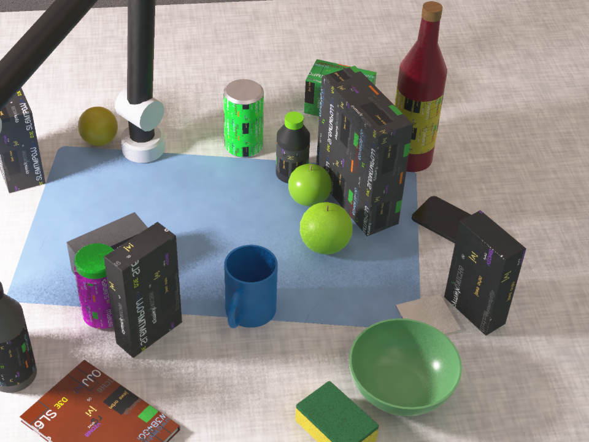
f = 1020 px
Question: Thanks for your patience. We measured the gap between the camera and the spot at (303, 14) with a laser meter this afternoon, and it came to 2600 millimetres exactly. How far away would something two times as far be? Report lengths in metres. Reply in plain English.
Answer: Going by the figure you gave, it's 5.2 metres.

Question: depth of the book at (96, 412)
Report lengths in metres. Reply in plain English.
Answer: The camera sees the book at (96, 412) at a depth of 1.71 metres.

